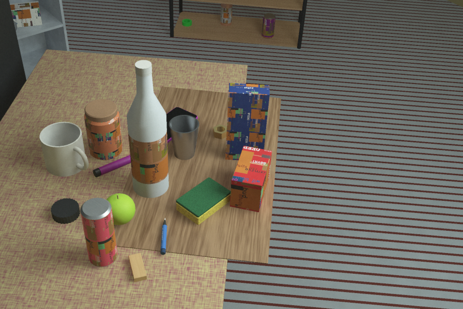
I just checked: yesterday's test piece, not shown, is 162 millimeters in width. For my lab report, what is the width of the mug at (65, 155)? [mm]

~85 millimeters

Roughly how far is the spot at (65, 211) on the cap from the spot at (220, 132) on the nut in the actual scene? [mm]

~408 millimeters

